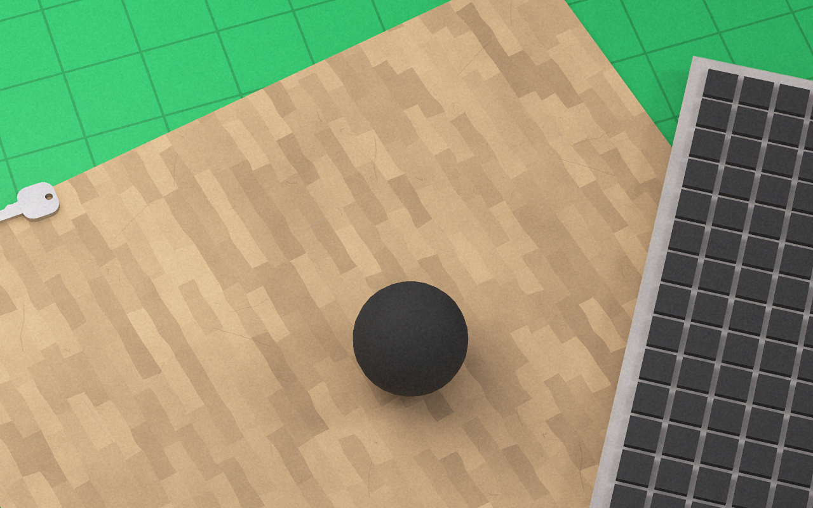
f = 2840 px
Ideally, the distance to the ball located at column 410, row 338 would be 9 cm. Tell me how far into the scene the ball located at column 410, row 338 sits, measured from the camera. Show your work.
Real size ~ 5.6 cm
Edge pixels: (353, 339), (467, 339)
Apparent size = 467 - 353 = 114 px
Distance from the camera = focal length * real size / apparent size = 2840 * 5.6 / 114 = 139.5 cm
